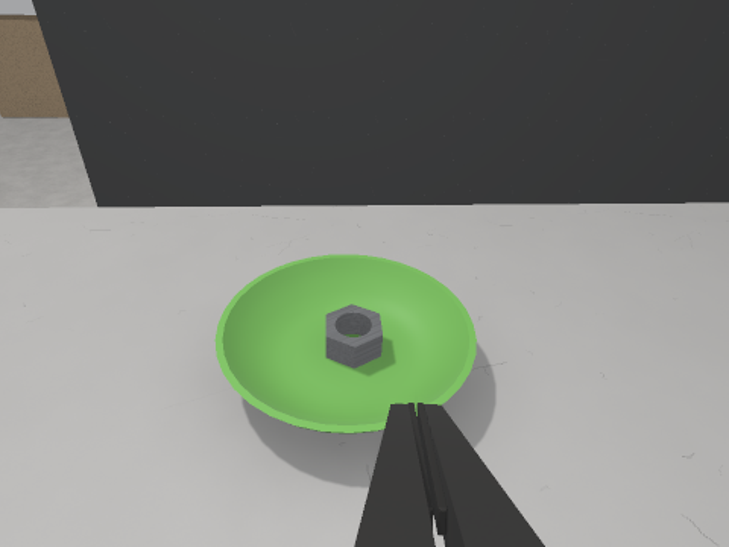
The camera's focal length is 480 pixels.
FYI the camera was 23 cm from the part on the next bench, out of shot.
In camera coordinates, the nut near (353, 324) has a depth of 23 cm.
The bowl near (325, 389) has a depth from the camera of 21 cm.
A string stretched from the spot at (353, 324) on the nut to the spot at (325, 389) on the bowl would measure 4 cm.
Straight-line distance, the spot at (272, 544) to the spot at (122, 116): 64 cm.
